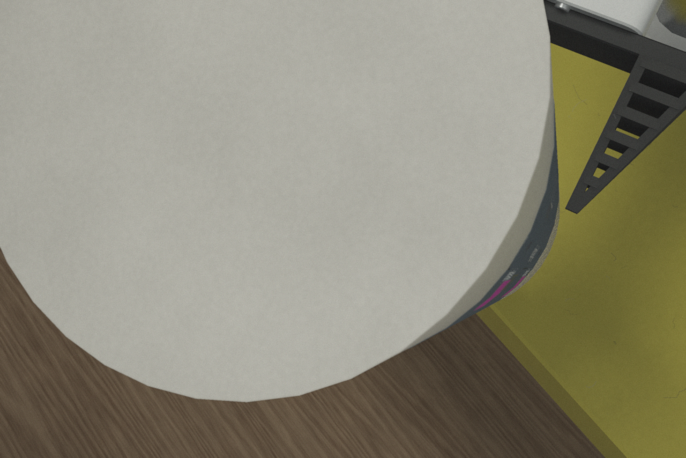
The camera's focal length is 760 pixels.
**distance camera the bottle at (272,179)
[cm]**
That's 10.4 cm.

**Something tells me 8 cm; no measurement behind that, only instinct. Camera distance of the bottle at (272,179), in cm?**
That's 10.4 cm.

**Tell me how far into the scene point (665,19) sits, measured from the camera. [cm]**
Roughly 51.4 cm.

